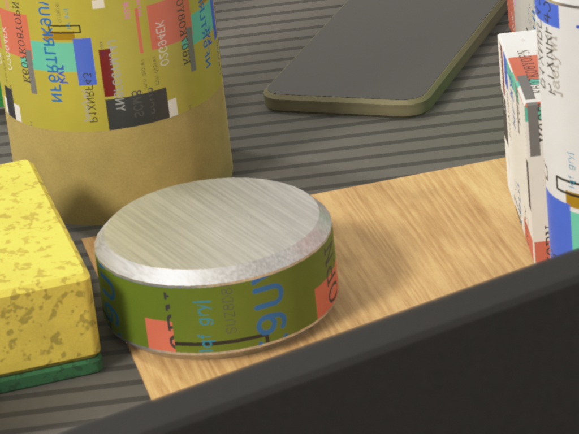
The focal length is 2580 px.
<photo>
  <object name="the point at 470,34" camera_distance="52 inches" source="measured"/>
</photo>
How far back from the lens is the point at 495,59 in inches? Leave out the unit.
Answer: 52
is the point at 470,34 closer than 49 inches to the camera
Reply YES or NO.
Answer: NO
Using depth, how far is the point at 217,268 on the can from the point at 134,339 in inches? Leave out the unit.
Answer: 2
